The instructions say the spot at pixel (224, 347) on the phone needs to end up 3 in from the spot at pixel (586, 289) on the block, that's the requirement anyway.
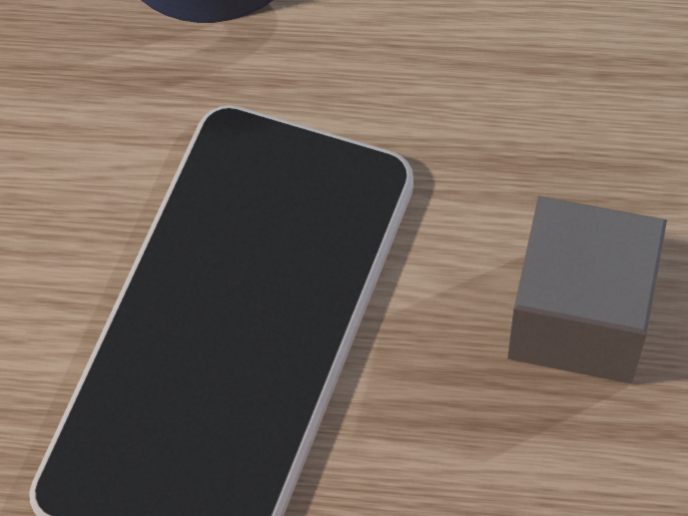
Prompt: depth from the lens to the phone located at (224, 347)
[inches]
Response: 20

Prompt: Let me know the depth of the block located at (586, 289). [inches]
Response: 19

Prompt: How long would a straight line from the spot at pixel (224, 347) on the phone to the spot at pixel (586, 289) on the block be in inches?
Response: 4

